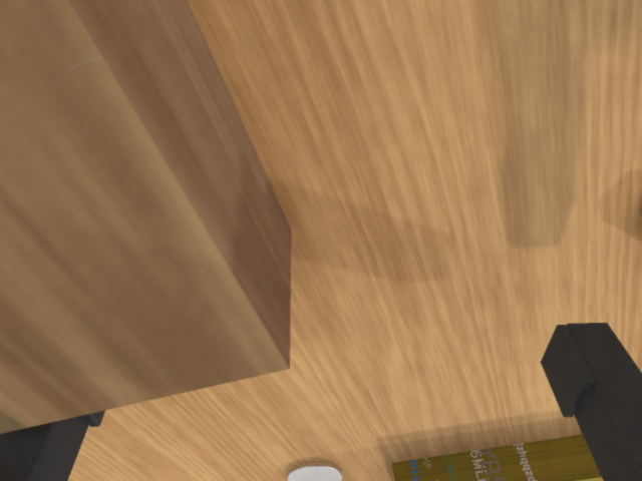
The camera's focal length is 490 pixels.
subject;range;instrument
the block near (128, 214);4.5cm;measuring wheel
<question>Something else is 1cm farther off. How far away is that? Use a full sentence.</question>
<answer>It works out to 5.5cm.</answer>
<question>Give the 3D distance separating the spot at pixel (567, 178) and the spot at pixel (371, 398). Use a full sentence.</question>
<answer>The segment joining the spot at pixel (567, 178) and the spot at pixel (371, 398) has a length of 6.7cm.</answer>
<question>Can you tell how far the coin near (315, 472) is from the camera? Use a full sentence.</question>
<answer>The coin near (315, 472) sits 13.7cm from the camera.</answer>
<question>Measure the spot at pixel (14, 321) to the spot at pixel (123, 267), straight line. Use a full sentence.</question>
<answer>Taking depth into account, the spot at pixel (14, 321) and the spot at pixel (123, 267) are 1.6cm apart.</answer>
